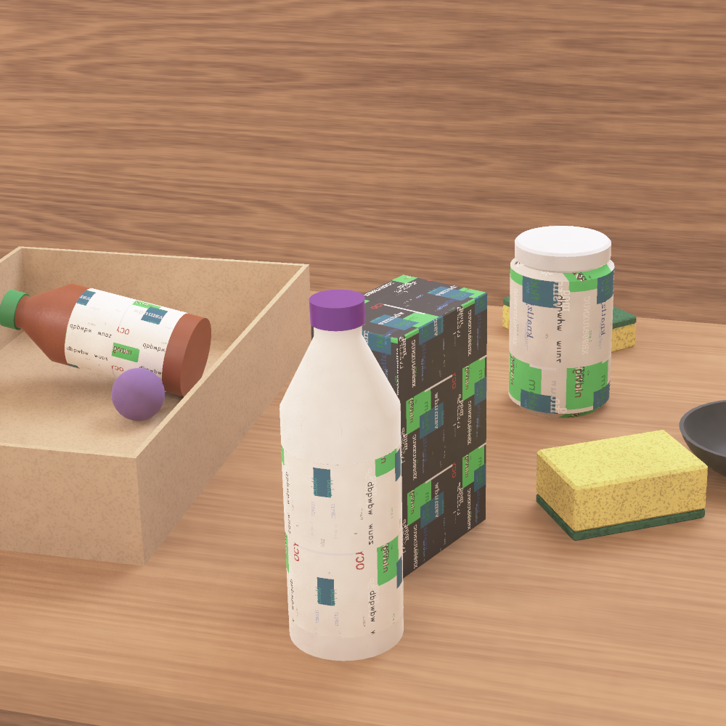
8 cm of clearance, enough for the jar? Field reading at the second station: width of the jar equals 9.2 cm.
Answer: no
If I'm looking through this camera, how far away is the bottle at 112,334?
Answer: around 151 cm
